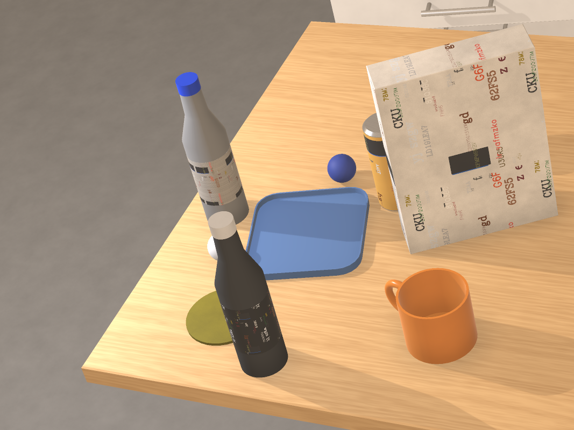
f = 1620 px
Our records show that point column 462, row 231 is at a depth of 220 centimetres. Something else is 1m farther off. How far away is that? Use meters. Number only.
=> 3.2
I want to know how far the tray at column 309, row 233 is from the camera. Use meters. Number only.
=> 2.29
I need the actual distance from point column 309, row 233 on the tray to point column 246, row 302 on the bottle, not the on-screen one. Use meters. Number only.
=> 0.3
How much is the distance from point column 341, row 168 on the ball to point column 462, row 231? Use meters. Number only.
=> 0.23
